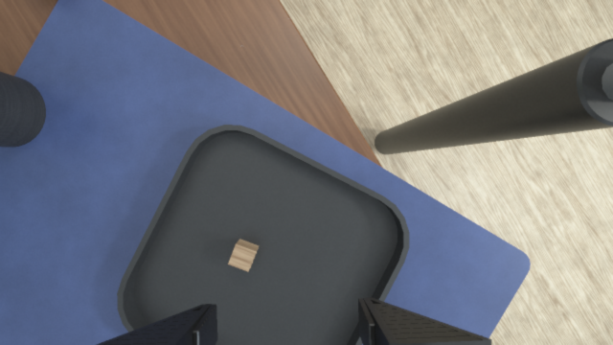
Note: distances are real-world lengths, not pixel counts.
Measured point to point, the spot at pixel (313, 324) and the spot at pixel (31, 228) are 12.2 inches apart.
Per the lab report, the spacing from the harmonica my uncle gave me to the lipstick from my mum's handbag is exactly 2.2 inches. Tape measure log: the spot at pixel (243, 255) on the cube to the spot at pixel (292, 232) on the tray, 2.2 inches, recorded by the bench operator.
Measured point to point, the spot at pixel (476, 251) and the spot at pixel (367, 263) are 4.8 inches apart.
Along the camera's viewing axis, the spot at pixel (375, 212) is 12.9 inches out.
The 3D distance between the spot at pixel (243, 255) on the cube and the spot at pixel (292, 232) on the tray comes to 2.2 inches.
